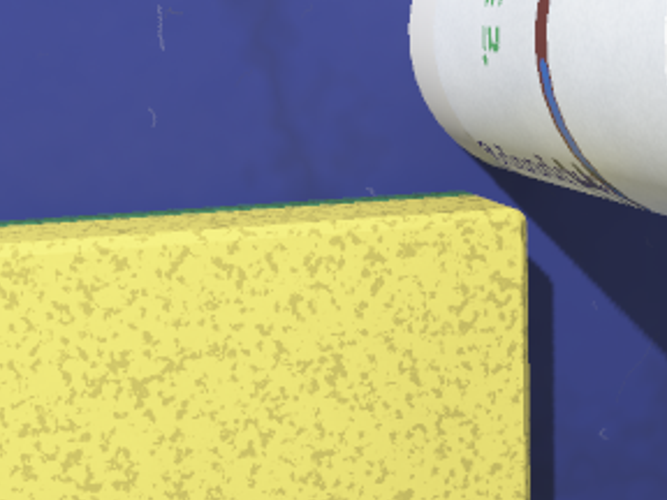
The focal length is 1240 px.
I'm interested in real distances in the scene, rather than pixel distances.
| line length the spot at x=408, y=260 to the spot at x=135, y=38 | 7 cm. |
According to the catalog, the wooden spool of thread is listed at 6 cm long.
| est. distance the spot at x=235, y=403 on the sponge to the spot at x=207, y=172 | 5 cm. |
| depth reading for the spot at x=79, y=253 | 21 cm. |
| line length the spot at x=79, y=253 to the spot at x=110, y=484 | 4 cm. |
